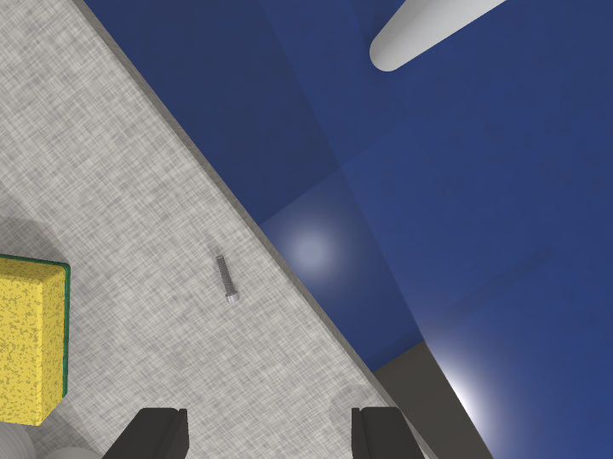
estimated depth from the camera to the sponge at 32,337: 0.263 m
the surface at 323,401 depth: 0.319 m
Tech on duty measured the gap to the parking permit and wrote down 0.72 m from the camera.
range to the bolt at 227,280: 0.287 m
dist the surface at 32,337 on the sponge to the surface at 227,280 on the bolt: 0.127 m
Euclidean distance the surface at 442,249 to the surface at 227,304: 0.916 m
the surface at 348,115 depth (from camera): 1.023 m
